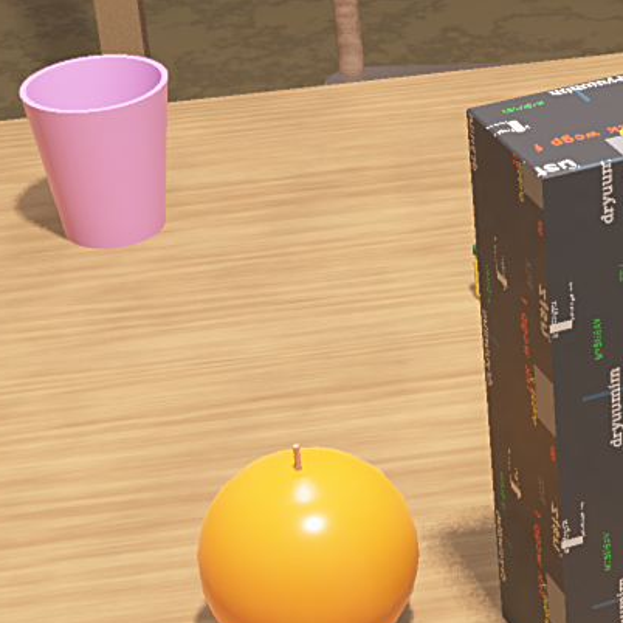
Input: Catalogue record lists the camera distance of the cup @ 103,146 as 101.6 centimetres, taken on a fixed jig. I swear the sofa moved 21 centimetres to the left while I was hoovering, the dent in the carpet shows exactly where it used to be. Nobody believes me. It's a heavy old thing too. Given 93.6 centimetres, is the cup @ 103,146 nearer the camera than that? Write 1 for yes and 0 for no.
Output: 0
